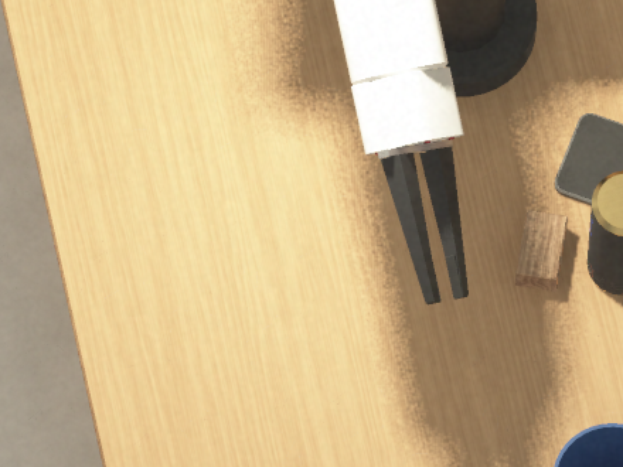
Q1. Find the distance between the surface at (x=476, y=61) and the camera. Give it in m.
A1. 4.66

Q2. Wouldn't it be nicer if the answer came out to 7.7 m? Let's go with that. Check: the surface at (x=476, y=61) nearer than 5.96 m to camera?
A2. yes

